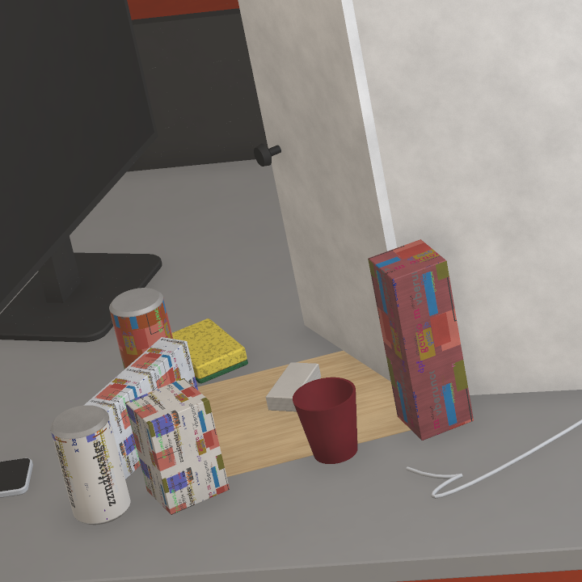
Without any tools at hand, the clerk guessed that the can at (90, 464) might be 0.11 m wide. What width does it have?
Approx. 0.06 m

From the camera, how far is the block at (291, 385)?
Approx. 2.9 m

